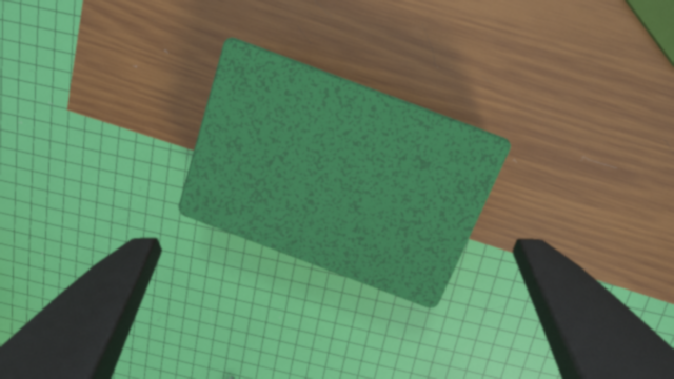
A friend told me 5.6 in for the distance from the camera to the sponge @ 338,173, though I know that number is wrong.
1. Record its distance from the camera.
The depth is 6.4 in.
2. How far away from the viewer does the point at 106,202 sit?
The depth is 8.3 in.
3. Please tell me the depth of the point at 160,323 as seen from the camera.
The depth is 8.7 in.
